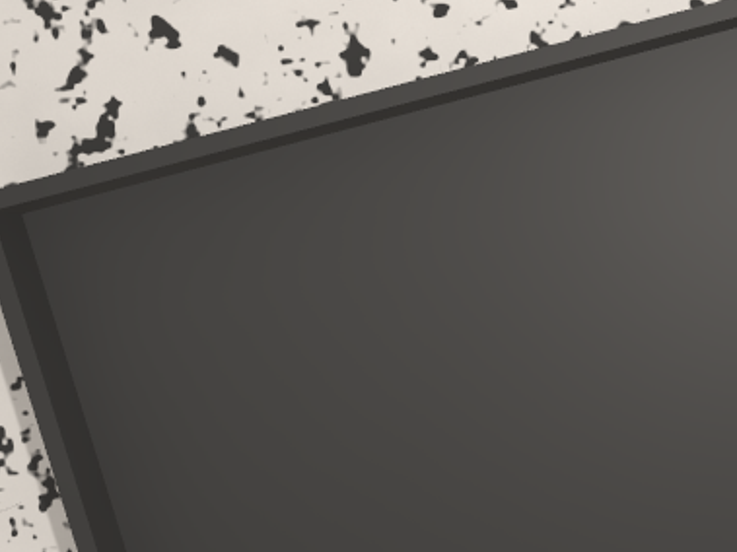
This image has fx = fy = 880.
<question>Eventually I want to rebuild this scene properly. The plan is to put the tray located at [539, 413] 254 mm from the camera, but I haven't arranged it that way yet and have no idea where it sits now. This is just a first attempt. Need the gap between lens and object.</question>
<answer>275 mm.</answer>
